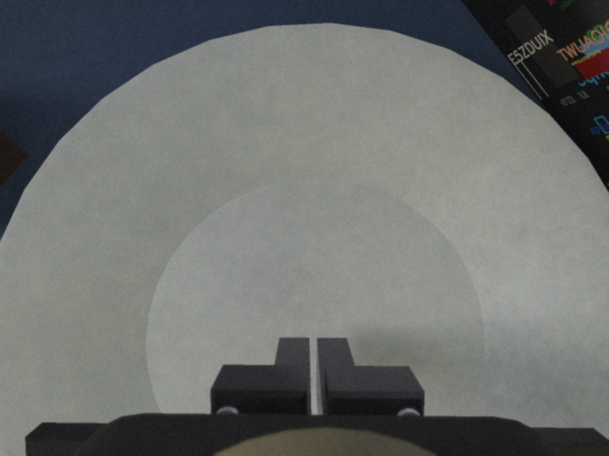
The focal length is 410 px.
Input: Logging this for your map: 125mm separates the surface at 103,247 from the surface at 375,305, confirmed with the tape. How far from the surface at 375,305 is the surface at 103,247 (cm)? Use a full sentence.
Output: The segment joining the surface at 103,247 and the surface at 375,305 has a length of 12.5 centimetres.
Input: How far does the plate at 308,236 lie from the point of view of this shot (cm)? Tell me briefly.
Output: The plate at 308,236 sits 18.8 centimetres from the camera.
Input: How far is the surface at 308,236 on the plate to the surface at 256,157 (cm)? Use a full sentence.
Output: Taking depth into account, the surface at 308,236 on the plate and the surface at 256,157 are 4.3 centimetres apart.
